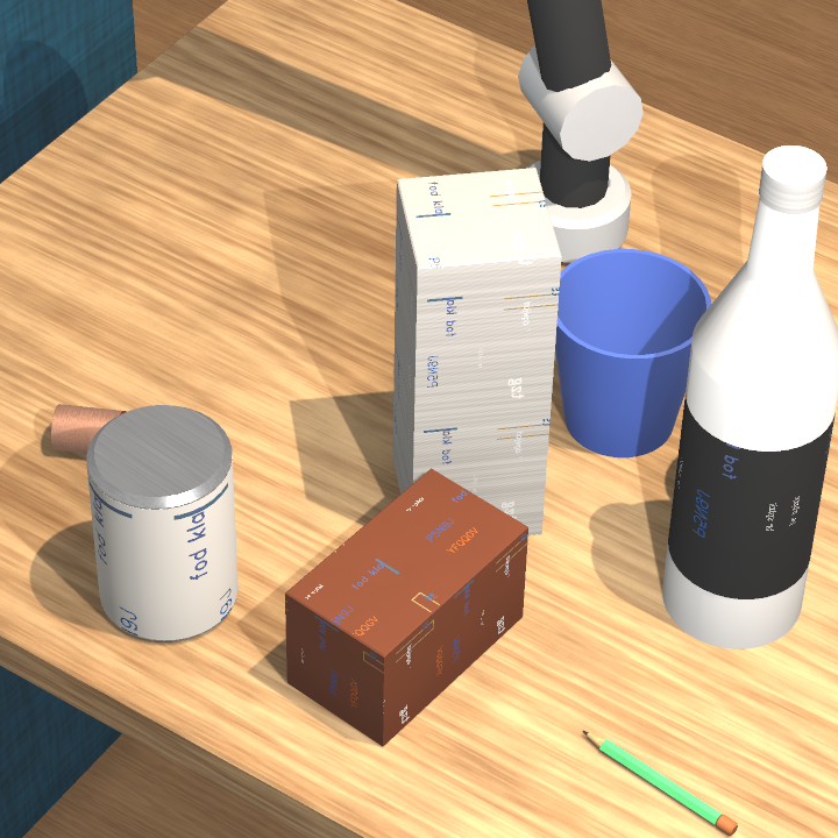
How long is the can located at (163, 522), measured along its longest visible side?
0.13 m
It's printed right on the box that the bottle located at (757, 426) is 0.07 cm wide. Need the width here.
Roughly 0.07 m. The 0.07 cm figure must have the wrong number or unit.
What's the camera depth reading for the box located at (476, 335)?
1.4 m
